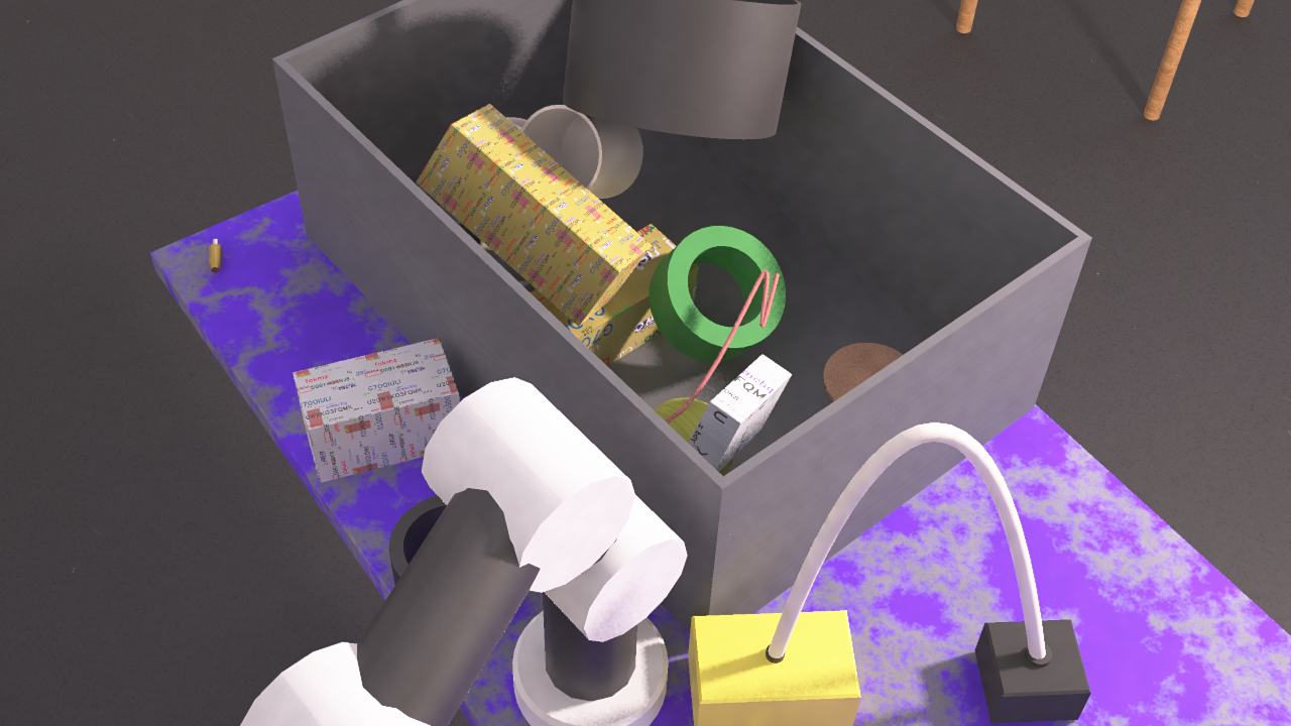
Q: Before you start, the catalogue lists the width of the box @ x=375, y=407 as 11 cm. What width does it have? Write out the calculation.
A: Physical size: about 11.0 cm (as stated)
Answer: 11.0 cm
